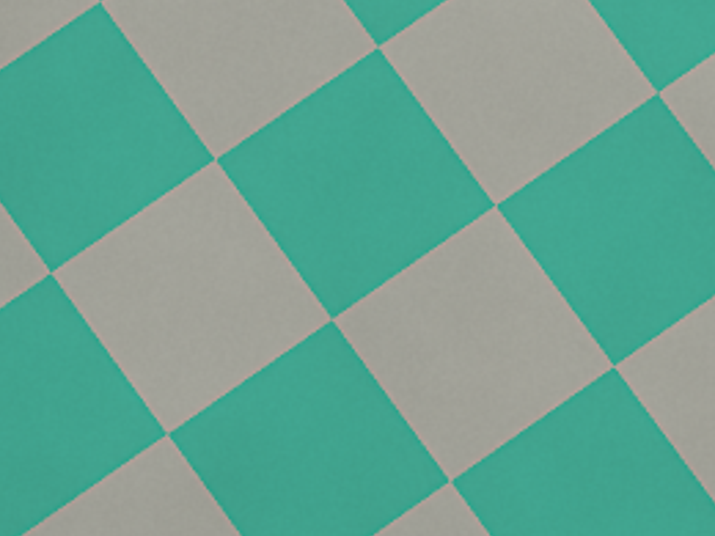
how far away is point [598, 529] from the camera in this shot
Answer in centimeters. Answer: 99.8
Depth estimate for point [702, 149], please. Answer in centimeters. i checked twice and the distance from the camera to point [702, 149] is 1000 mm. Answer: 100
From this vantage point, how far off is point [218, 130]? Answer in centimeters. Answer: 99.9
